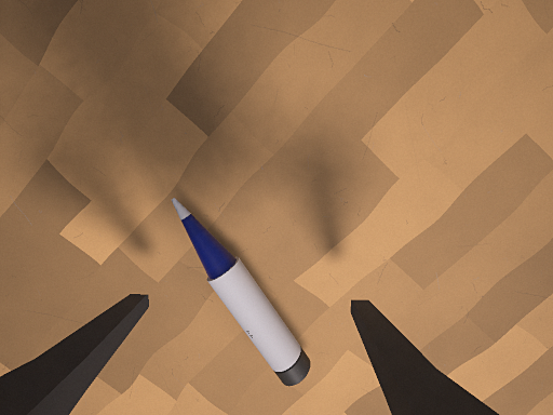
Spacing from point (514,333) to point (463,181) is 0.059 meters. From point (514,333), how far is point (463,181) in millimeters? 59 mm
